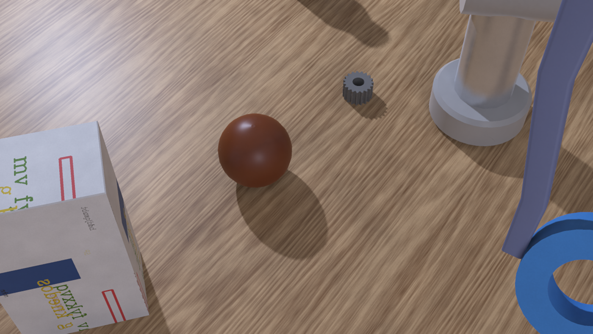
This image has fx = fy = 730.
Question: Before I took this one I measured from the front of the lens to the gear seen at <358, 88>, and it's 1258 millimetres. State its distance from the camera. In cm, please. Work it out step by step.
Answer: Distance = 125.8 cm, as given
Answer: 125.8 cm
